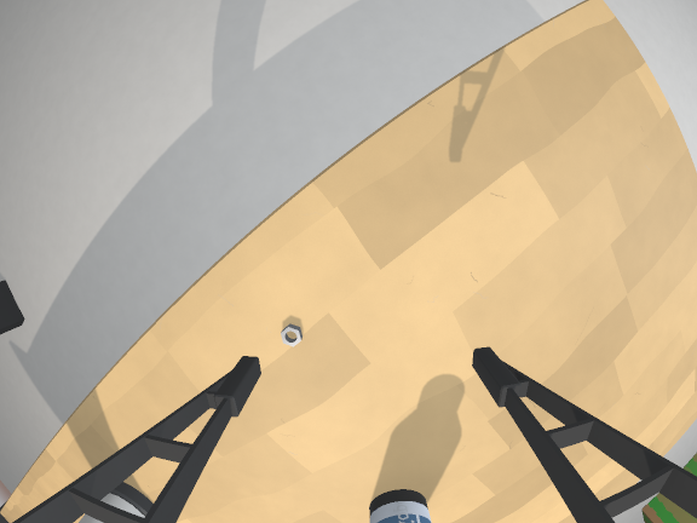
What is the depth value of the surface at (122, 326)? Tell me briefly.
Looks like 41.5 inches.
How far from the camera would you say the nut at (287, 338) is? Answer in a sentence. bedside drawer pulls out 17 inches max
The nut at (287, 338) sits about 8.5 inches away.
